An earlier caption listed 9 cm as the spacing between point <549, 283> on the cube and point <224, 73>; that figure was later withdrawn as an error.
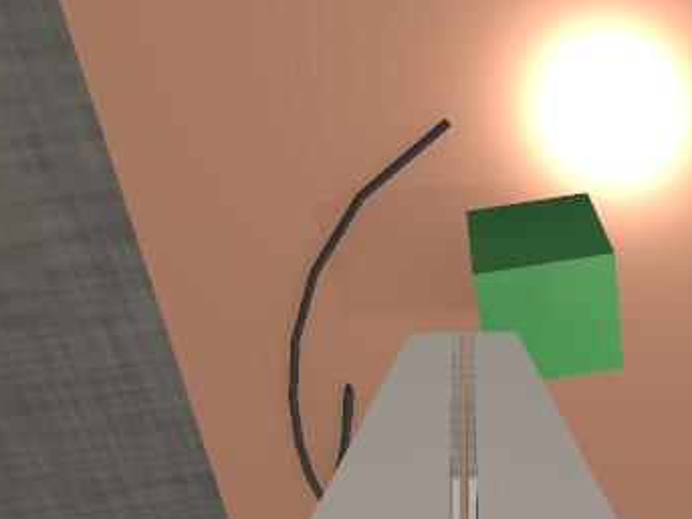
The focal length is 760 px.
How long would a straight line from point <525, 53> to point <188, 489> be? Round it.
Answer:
21 cm
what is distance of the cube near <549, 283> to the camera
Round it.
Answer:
21 cm
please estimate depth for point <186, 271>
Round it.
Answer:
26 cm
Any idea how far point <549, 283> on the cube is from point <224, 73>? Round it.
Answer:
11 cm
